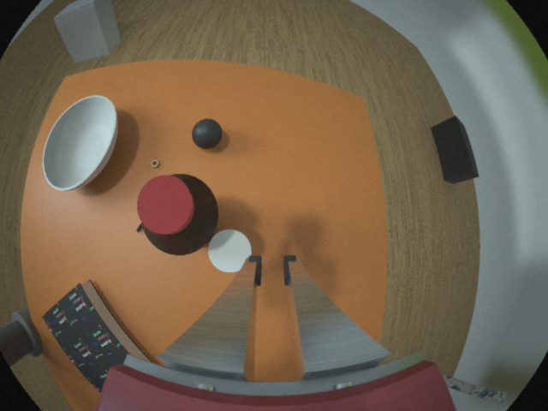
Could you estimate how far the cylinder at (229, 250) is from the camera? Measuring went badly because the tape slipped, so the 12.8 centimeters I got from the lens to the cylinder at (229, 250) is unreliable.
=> approximately 17 centimeters
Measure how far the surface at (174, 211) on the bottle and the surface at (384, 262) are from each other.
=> approximately 35.3 centimeters
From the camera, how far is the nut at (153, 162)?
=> approximately 21.1 centimeters
